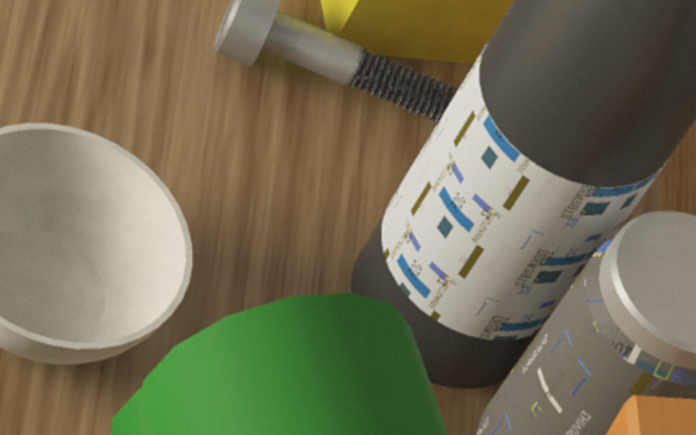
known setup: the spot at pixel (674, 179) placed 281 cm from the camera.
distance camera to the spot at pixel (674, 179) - 281 cm
